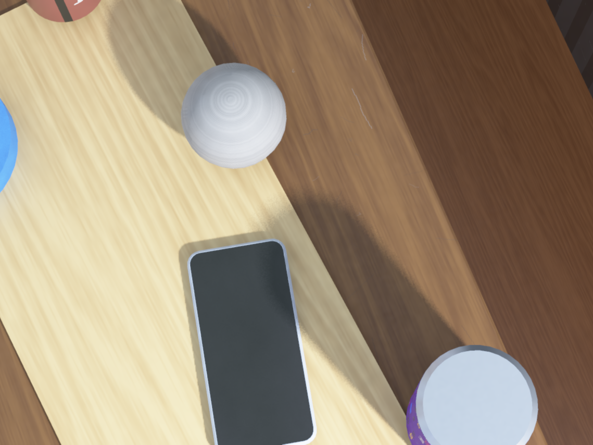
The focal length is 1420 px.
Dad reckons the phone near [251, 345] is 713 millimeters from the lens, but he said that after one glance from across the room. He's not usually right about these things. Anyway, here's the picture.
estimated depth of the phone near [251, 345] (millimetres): 969
